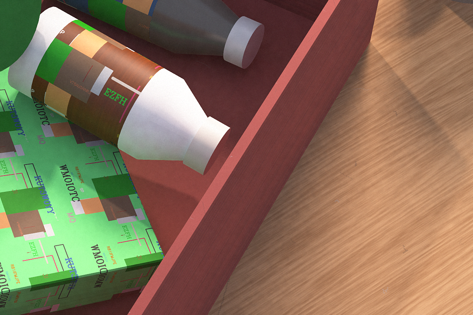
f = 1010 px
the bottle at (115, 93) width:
0.05 m
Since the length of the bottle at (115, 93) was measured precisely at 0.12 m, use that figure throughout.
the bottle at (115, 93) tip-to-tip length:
0.12 m
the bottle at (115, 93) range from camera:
0.543 m
